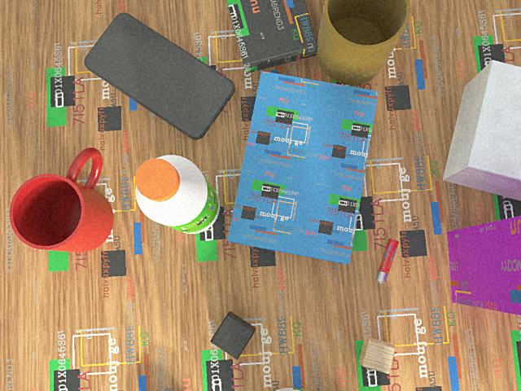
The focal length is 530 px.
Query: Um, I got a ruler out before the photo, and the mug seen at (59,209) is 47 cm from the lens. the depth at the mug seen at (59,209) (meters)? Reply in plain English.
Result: The depth is 0.47m.
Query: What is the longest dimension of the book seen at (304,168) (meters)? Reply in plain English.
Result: It's 0.152m long.
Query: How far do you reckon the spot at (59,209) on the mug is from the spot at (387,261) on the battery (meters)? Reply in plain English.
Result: It comes to 0.29m.
